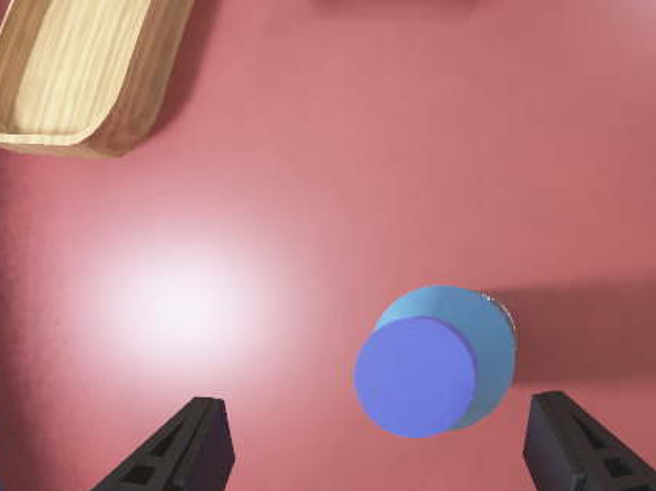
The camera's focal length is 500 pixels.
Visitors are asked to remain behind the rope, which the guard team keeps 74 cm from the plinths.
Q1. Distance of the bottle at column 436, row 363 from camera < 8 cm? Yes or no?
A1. No

